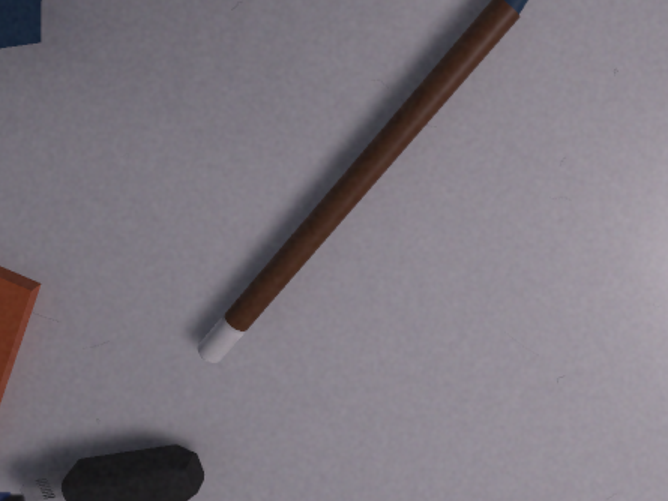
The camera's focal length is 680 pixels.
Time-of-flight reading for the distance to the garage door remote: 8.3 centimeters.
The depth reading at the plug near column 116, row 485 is 21.3 centimeters.
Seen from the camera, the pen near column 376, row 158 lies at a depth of 17.2 centimeters.
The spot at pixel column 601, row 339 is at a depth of 18.9 centimeters.
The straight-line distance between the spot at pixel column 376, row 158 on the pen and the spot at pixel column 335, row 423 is 8.7 centimeters.
